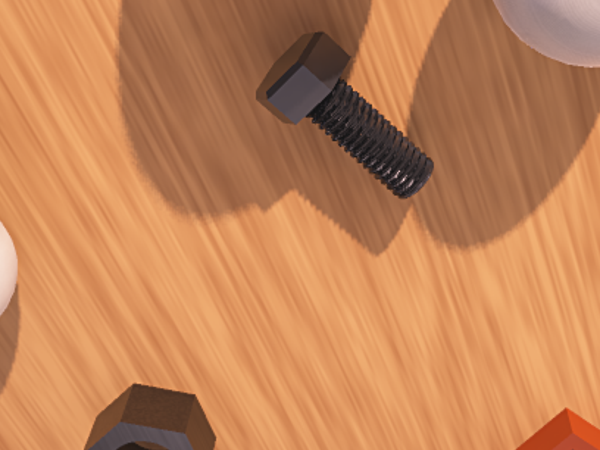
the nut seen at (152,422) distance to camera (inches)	12.8
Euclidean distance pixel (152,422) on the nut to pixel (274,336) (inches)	2
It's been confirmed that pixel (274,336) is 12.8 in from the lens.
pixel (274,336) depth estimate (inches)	12.8
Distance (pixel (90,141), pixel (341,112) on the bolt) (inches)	3.3
